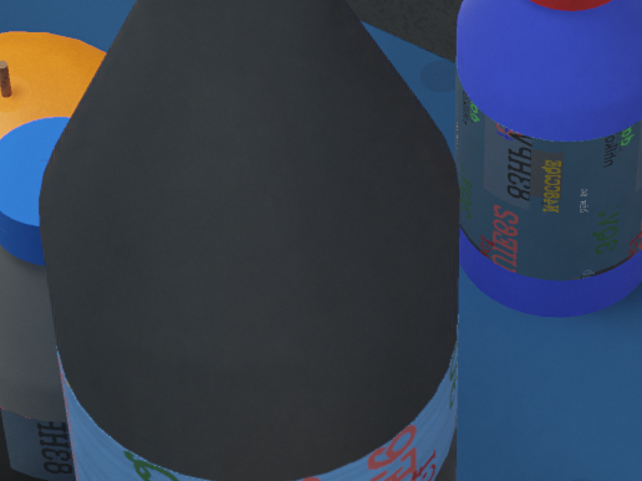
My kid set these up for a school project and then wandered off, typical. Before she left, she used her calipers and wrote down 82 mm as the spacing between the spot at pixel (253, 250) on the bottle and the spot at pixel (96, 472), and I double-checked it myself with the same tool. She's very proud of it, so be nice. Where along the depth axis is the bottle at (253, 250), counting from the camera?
That's 519 mm.
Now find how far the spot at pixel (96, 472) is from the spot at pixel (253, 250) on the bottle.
According to the information above, 82 mm.
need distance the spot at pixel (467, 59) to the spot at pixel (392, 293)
I get 193 mm.
